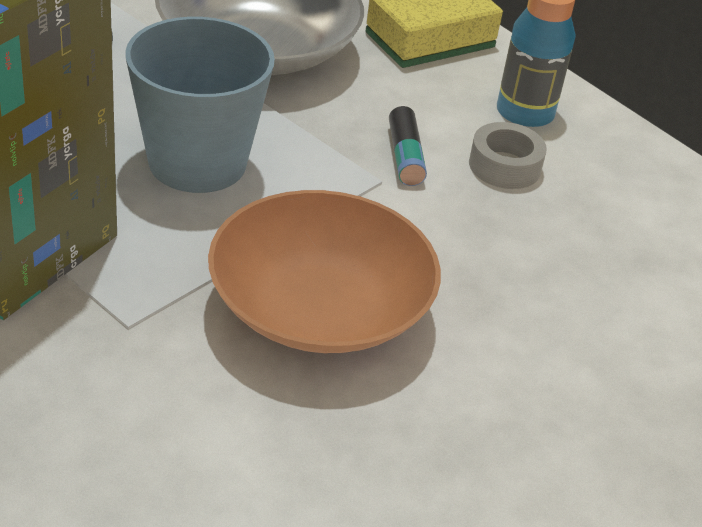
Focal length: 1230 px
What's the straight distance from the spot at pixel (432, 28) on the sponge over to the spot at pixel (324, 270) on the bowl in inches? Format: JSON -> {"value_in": 10.1}
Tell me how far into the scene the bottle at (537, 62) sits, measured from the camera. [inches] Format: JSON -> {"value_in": 32.7}
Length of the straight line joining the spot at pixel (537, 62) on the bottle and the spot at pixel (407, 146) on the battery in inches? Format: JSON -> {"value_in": 4.4}
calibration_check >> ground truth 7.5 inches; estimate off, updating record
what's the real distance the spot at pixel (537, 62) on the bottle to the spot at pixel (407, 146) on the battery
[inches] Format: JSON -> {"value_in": 7.5}
